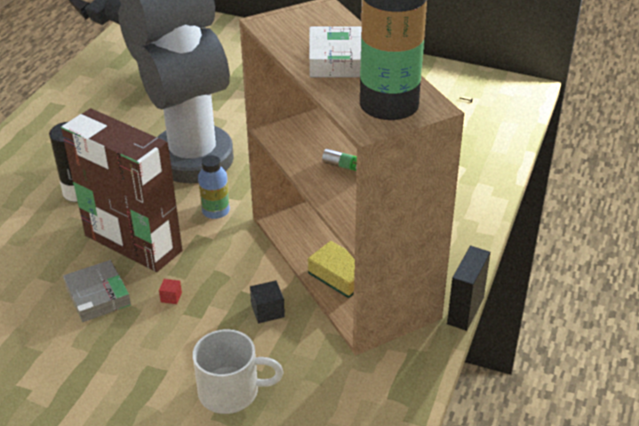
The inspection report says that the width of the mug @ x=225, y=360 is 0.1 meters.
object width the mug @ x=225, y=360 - 0.1 meters
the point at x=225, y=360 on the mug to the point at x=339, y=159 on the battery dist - 0.3 meters
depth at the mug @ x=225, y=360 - 1.4 meters
